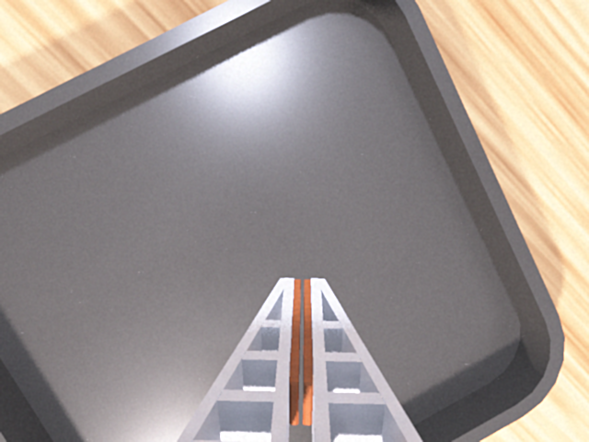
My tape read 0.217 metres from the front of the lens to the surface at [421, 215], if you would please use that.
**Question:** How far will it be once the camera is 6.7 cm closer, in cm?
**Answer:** 15 cm.

